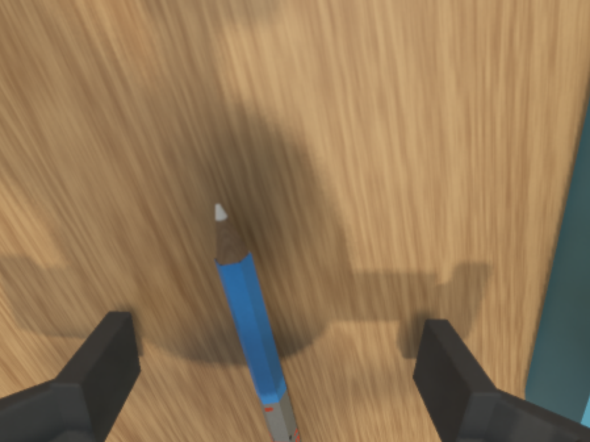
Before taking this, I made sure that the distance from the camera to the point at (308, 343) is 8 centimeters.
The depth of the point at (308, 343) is 8 centimeters.
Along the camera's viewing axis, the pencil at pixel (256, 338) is 7 centimeters out.
